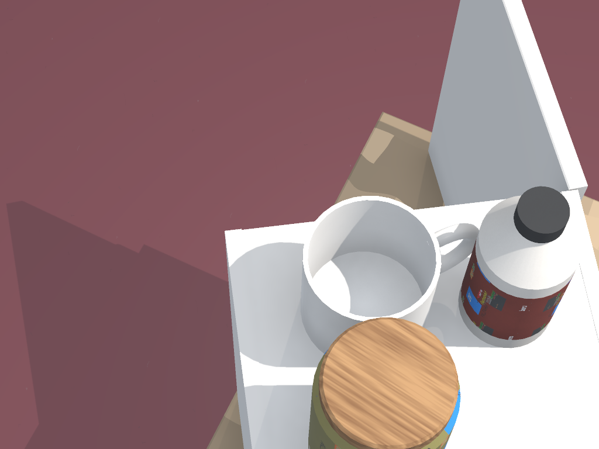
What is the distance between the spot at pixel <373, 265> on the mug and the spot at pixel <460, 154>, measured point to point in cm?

Approximately 34.7 centimetres.

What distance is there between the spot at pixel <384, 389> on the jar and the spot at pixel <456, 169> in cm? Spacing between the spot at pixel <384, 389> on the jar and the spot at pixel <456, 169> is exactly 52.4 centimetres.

52.4 centimetres.

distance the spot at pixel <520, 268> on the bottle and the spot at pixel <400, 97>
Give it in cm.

Approximately 135.7 centimetres.

